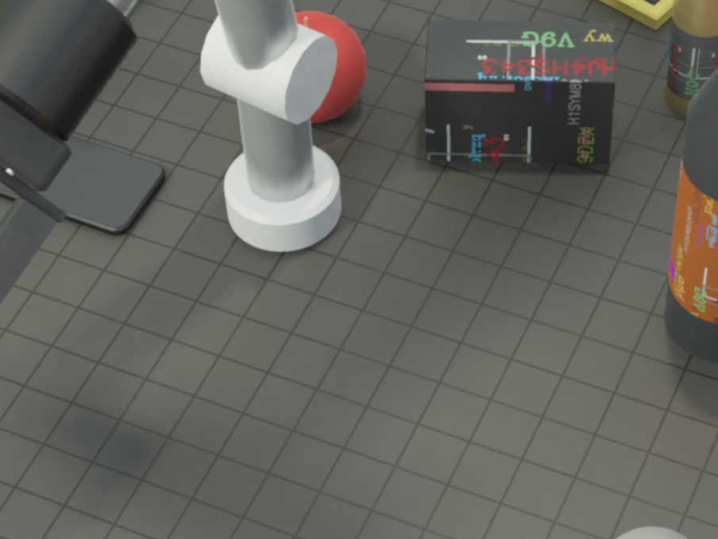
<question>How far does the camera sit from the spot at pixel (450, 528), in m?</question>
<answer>1.237 m.</answer>
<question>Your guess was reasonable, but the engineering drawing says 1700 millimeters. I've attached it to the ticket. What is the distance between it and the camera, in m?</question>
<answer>1.7 m.</answer>
